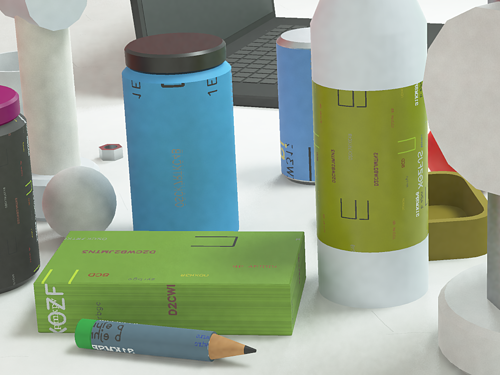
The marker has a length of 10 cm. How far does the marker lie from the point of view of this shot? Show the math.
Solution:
Physical size = 10.0 cm (from the question)
Edge pixels: (74, 332), (256, 350)
Size in the image = √((256 − 74)² + (350 − 332)²) = 183 px
Focal length ≈ 1470 px
Depth = focal length × physical size ÷ size in the image = 1470 × 10.0 ÷ 183 = 80.3 cm
